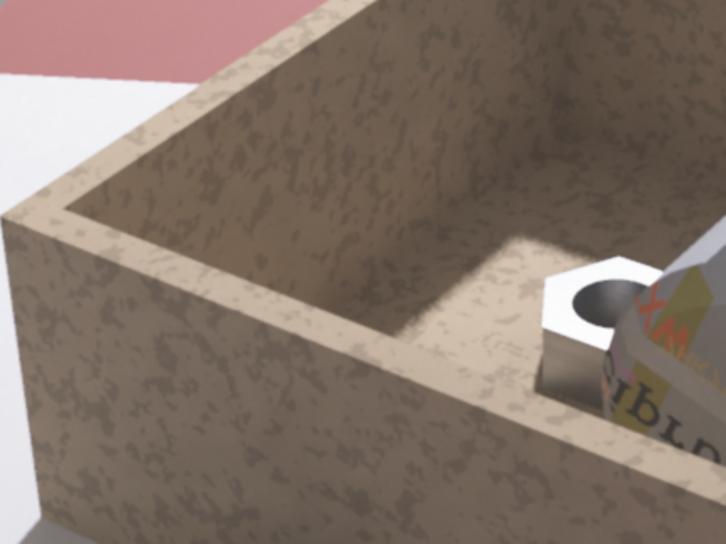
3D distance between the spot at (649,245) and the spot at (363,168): 3 inches
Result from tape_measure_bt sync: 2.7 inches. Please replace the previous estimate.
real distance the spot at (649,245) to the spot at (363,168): 2.7 inches
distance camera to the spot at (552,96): 23.5 inches
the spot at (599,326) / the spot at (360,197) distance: 2.2 inches
